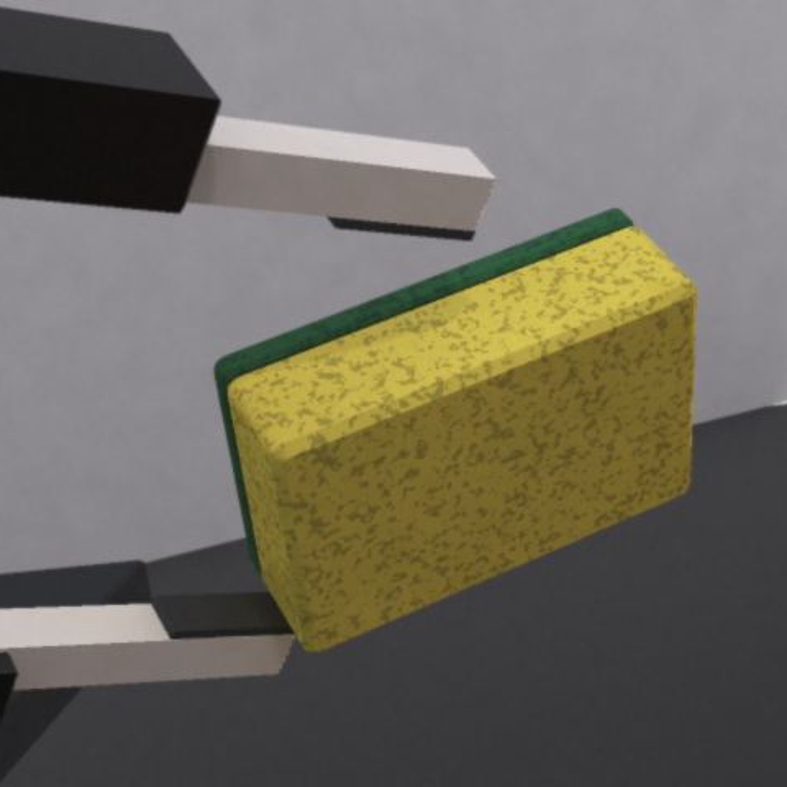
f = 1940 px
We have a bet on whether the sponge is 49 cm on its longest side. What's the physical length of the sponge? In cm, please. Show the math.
Distance from the camera ≈ 39.1 cm
Edge pixels: (241, 515), (694, 342)
Apparent span = √((694 - 241)² + (515 - 342)²) = 485 px
True span = distance from the camera × apparent span / focal length = 39.1 × 485 / 1940 = 9.8 cm
